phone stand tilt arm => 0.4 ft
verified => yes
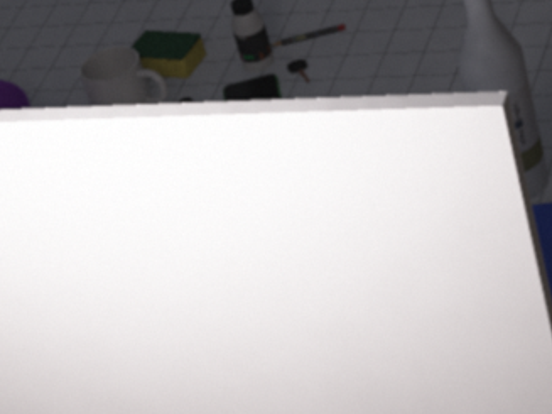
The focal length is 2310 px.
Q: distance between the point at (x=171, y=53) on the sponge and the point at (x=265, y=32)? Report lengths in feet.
0.4

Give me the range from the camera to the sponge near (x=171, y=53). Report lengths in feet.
10.3

